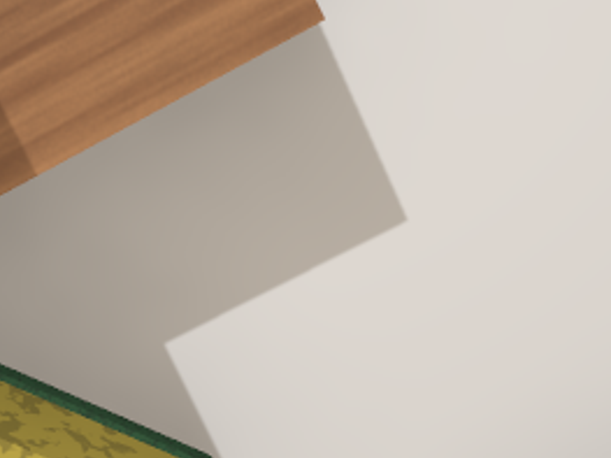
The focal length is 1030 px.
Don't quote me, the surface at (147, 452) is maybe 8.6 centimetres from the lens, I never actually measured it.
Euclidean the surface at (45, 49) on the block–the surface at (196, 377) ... 6.7 centimetres
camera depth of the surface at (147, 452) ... 17.8 centimetres
